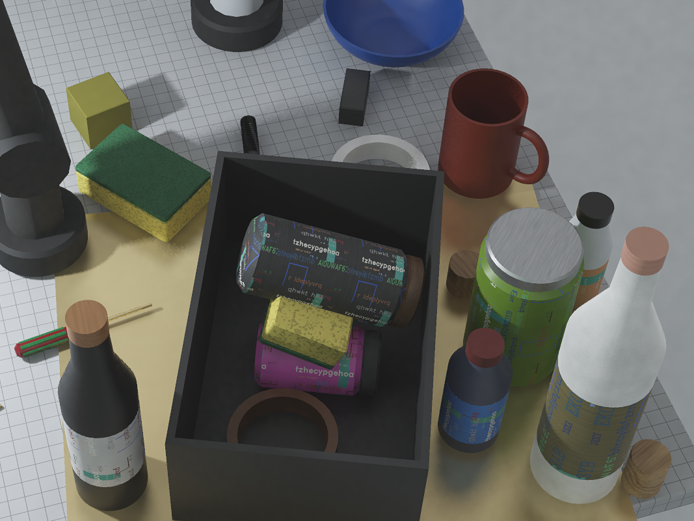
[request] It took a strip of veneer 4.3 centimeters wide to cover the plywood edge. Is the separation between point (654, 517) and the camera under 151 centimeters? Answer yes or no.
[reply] no
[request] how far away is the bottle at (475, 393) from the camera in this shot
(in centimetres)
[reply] Depth: 119.4 centimeters.
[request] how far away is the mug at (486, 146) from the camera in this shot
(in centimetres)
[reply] Close to 138.2 centimeters.
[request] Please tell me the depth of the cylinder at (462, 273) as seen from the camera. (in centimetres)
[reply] 134.3 centimeters or so.
